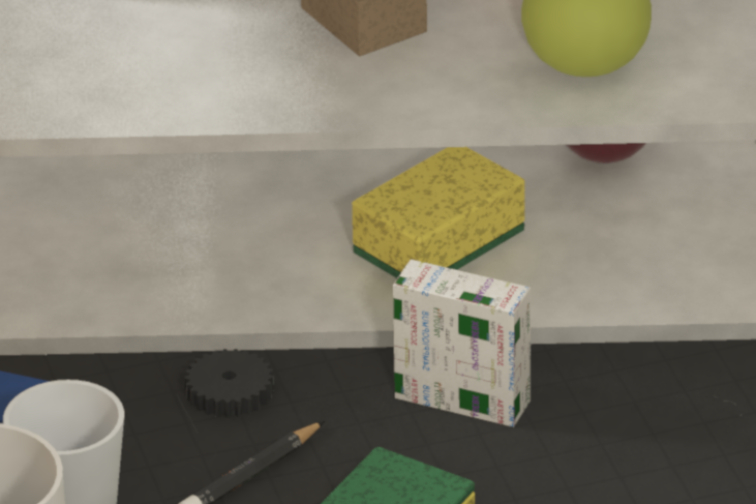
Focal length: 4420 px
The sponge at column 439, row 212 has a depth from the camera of 2.73 m.
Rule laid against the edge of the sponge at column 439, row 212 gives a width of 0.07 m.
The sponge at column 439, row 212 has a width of 0.07 m.
